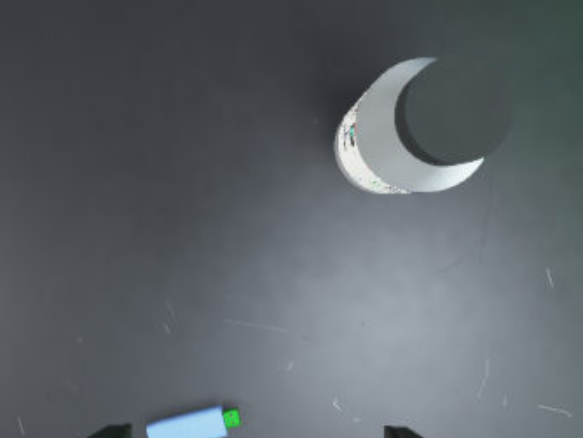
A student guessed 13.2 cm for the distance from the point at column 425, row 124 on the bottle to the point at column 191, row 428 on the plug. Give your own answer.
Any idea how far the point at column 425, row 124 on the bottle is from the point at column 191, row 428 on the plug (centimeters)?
17.7
